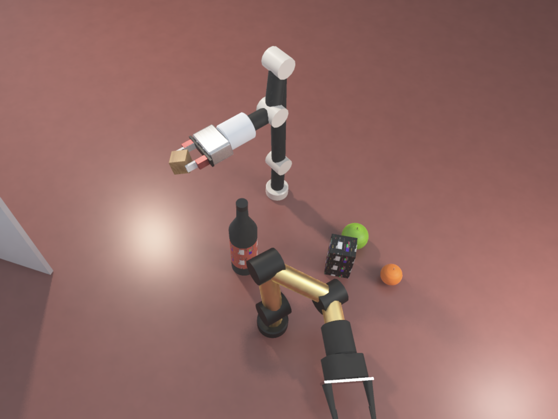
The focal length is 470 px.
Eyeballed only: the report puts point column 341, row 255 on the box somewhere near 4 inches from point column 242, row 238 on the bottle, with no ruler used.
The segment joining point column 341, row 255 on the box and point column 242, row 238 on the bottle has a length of 10.9 inches.
